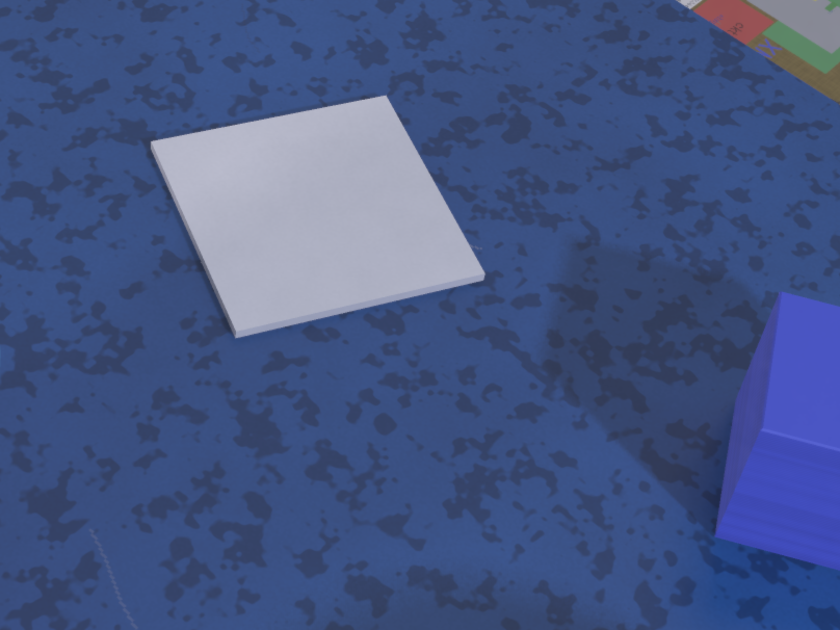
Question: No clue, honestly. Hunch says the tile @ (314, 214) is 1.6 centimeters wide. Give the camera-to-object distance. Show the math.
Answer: Actual span ≈ 5.6 cm
Edge pixels: (191, 240), (433, 183)
Apparent span = √((433 - 191)² + (240 - 183)²) = 249 px
Focal length ≈ 2050 px
Depth = focal length × actual span / apparent span = 2050 × 5.6 / 249 = 46.1 cm
